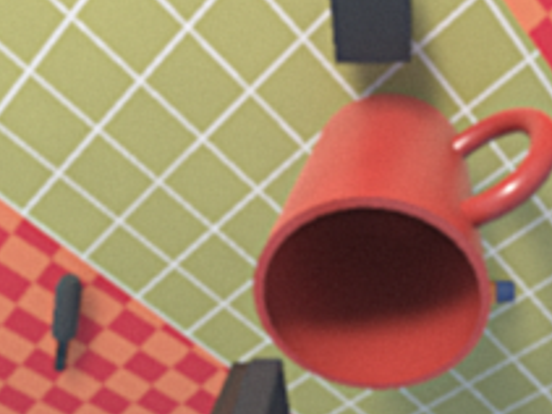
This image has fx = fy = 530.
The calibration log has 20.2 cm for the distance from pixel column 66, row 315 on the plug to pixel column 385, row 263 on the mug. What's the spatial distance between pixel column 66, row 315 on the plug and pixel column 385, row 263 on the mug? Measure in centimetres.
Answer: 20.2 cm.
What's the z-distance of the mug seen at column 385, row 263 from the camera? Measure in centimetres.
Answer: ~26.6 cm.
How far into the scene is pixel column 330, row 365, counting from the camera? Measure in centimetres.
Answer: ~20 cm.
